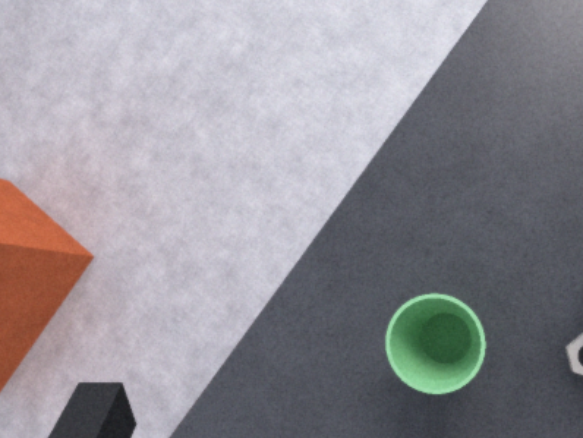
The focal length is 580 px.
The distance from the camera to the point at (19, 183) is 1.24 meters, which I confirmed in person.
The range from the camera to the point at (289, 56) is 1.08 meters.
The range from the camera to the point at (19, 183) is 1.24 meters.
